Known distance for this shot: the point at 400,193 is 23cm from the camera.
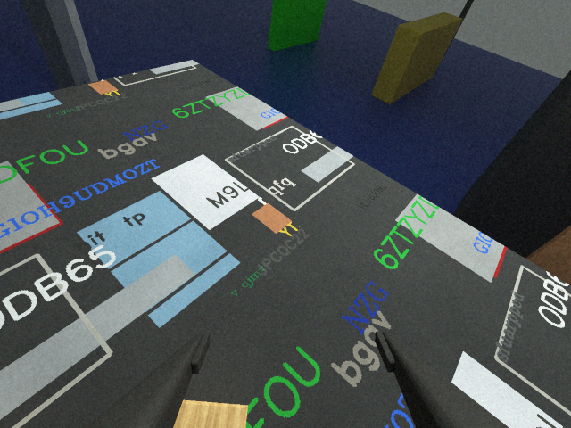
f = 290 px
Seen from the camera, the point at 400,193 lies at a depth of 23cm.
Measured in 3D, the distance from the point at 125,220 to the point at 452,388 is 17.3cm.
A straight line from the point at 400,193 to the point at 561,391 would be 14.2cm long.
